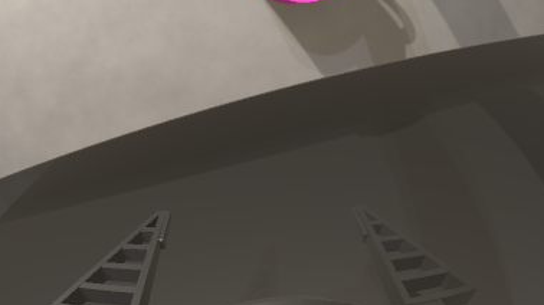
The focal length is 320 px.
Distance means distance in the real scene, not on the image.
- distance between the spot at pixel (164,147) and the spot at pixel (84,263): 13.2 inches
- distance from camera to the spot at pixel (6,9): 10.8 inches
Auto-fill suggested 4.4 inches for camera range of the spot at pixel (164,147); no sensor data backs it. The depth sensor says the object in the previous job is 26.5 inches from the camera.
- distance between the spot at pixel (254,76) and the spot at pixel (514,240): 12.3 inches
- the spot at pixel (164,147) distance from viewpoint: 24.8 inches
